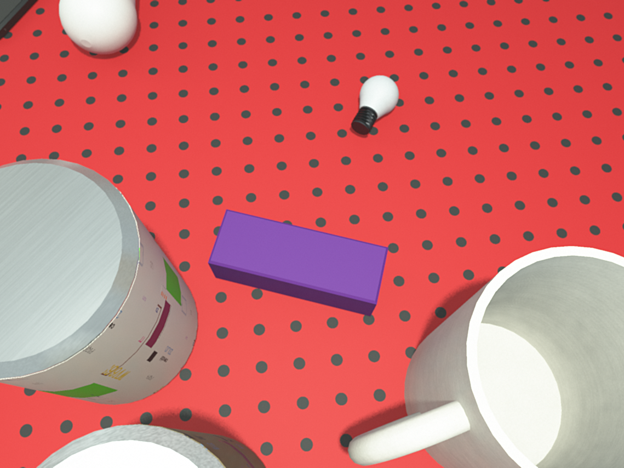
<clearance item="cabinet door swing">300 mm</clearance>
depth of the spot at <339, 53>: 332 mm
